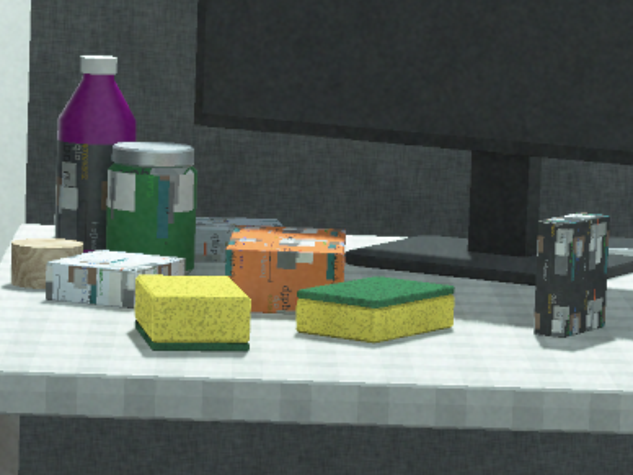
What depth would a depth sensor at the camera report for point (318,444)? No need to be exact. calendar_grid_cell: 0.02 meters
about 3.3 meters
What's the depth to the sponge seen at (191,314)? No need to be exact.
about 2.4 meters
